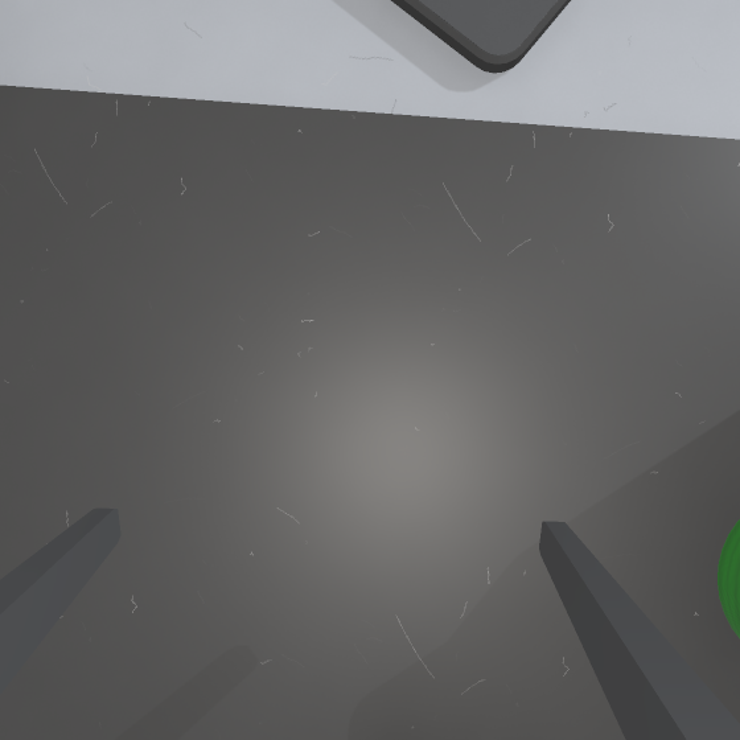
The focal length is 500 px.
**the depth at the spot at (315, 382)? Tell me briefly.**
The spot at (315, 382) sits about 6.9 inches away.

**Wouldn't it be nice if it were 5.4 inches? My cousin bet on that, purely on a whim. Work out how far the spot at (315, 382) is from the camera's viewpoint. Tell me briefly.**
Approximately 6.9 inches.

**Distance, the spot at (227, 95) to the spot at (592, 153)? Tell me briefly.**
Roughly 5.2 inches.

